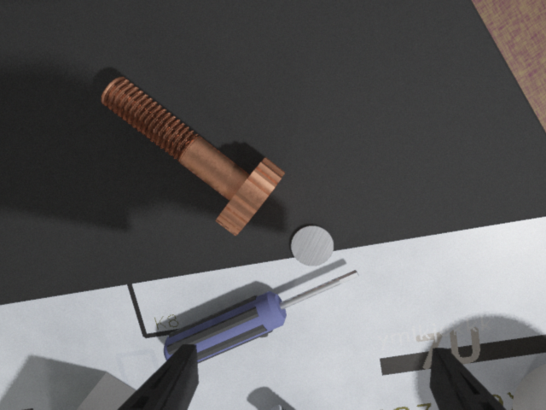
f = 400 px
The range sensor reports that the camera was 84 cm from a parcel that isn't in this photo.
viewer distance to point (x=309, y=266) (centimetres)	21.7
